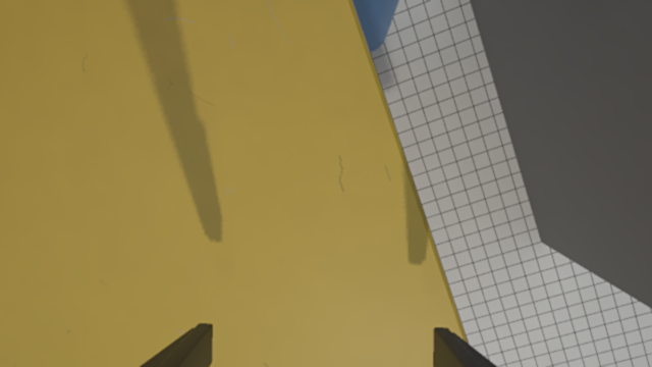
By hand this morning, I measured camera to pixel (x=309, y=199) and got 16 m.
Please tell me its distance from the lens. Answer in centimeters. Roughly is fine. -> Roughly 16cm. The 16 m figure must have the wrong number or unit.
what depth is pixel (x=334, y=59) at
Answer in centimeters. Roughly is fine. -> about 15cm
